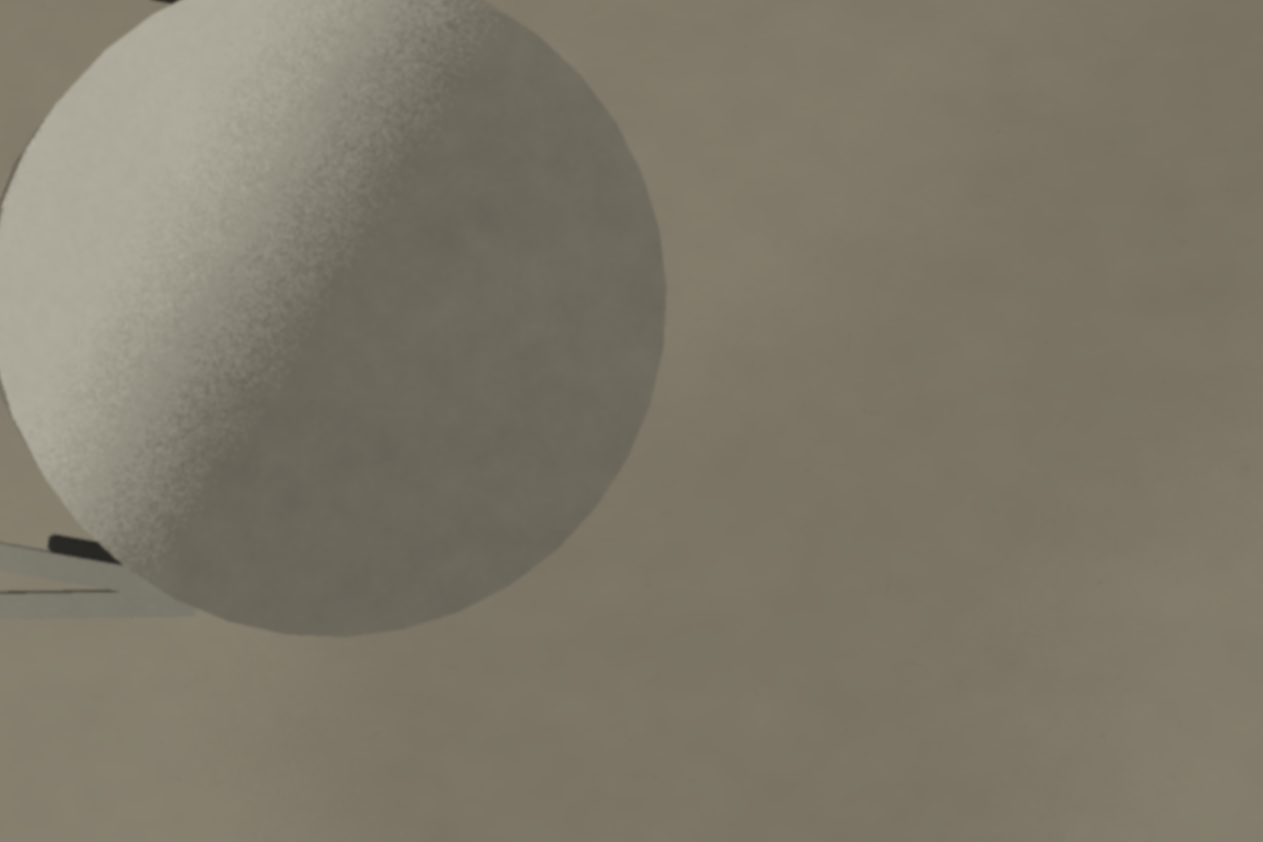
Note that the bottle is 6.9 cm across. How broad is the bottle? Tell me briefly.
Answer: That's given as 6.9 cm.
